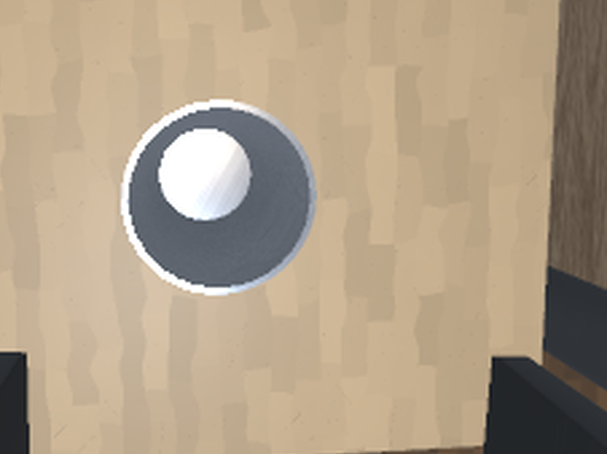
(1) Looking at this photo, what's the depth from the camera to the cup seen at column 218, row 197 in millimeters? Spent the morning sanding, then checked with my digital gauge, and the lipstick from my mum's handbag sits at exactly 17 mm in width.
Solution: Its depth is about 367 mm.
